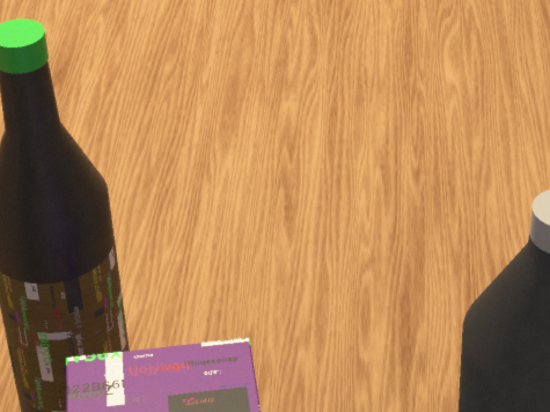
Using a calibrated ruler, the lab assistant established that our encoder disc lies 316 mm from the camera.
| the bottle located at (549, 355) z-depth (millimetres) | 701 |
